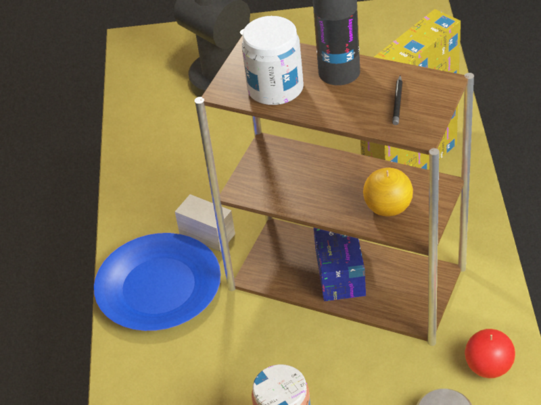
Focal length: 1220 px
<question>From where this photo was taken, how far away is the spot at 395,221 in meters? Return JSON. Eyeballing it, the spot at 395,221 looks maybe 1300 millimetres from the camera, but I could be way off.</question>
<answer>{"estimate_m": 1.81}</answer>
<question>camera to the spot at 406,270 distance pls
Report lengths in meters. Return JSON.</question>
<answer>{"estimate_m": 2.01}</answer>
